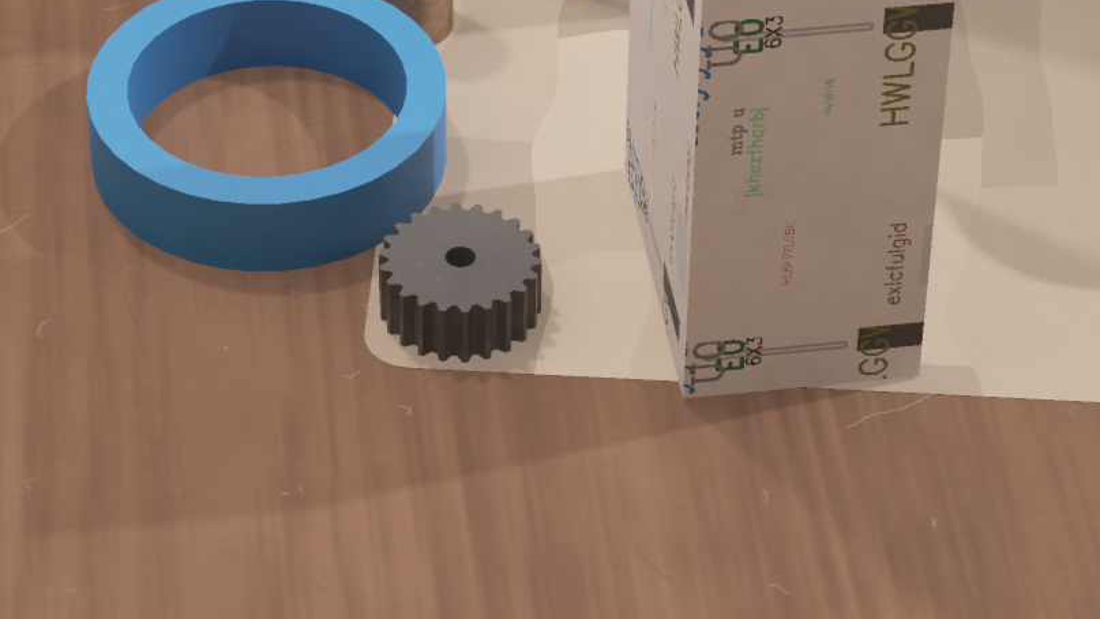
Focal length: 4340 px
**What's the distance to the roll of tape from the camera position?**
About 1144mm.

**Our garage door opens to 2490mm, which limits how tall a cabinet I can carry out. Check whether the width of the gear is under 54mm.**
Yes

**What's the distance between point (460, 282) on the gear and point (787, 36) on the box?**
I'd say 131mm.

